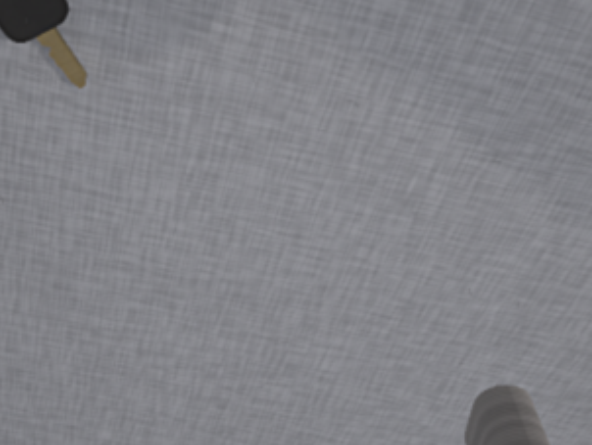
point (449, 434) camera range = 34 cm
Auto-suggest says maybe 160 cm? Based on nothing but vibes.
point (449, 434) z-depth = 34 cm
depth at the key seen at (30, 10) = 21 cm
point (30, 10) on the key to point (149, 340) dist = 15 cm
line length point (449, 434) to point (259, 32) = 22 cm
